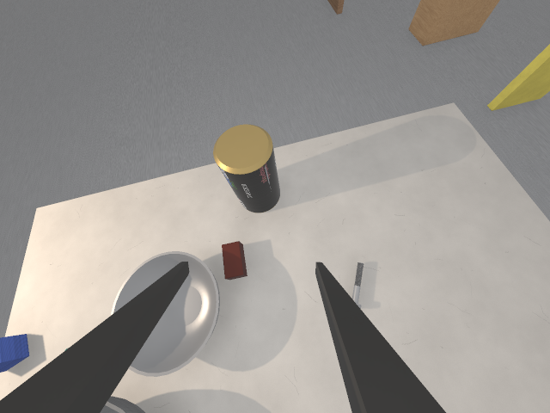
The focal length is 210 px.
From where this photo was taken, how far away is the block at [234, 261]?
27.5 cm

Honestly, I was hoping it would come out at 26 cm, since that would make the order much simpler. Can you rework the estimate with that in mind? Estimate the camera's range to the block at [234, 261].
27.5 cm

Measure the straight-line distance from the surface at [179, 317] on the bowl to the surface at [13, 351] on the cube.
21.1 cm

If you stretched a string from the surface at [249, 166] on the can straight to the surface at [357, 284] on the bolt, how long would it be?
19.7 cm

